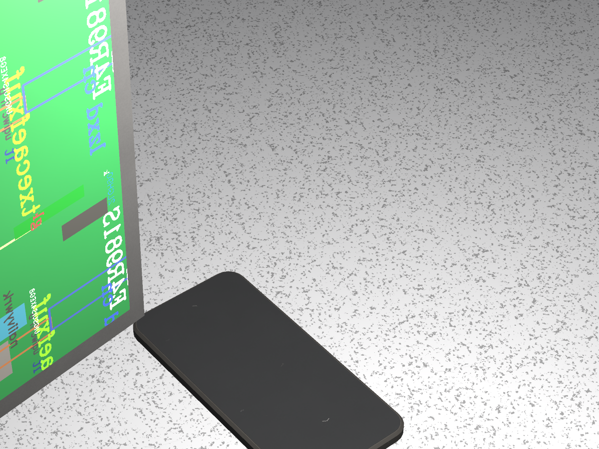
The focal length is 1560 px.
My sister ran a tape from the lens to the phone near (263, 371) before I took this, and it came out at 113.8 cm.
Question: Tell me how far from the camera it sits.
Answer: 113.8 cm.

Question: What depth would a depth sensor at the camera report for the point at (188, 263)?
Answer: 123.8 cm.

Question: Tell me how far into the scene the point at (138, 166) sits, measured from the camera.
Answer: 132.6 cm.

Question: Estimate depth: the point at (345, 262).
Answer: 124.3 cm.

